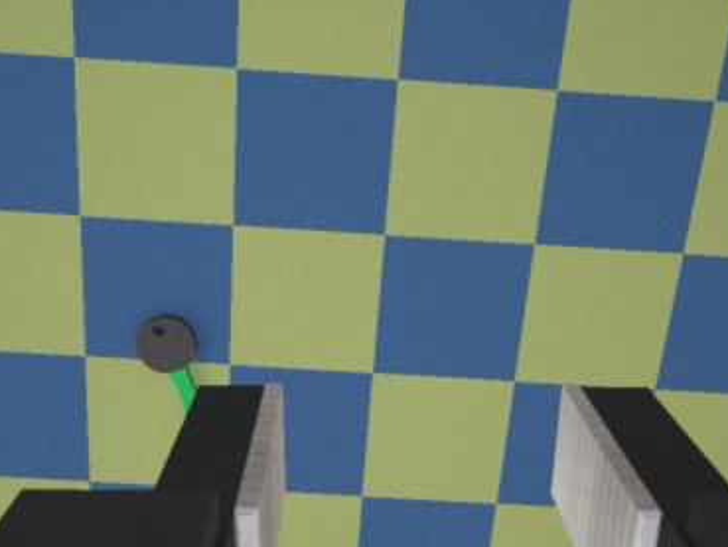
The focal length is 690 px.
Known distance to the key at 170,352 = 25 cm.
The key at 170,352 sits 25 cm from the camera.
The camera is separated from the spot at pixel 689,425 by 27 cm.
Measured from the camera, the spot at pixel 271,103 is 23 cm away.
